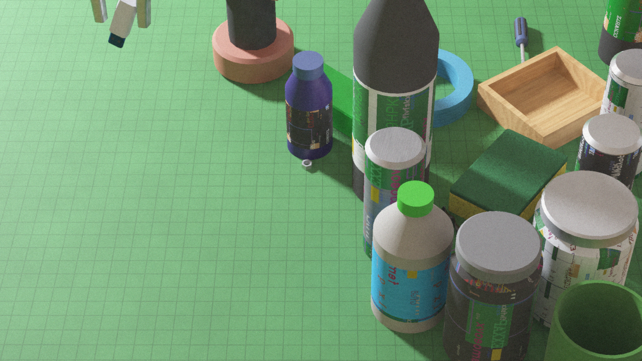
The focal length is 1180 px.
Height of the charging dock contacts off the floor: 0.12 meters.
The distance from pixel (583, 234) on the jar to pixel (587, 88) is 0.34 meters.
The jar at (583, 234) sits 0.95 meters from the camera.
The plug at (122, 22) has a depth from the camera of 0.91 meters.
